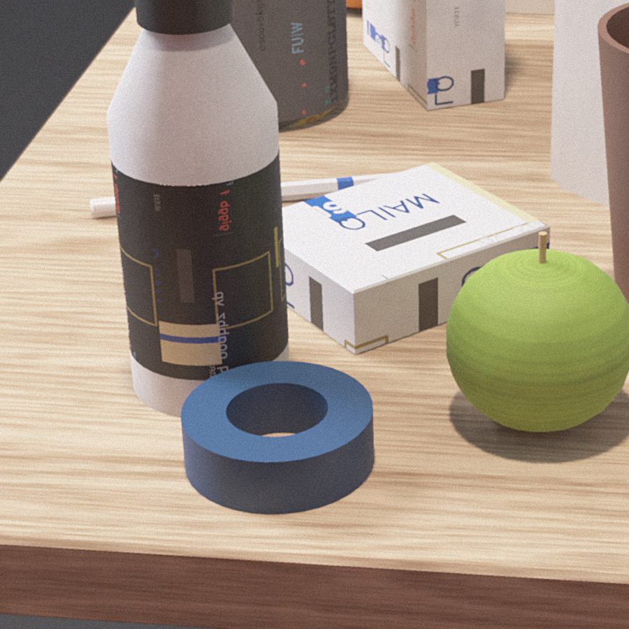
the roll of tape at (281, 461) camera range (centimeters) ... 53.8
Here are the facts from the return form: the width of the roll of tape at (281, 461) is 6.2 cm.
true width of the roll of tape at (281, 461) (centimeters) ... 6.2
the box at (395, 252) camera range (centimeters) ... 68.2
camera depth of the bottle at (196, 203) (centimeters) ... 59
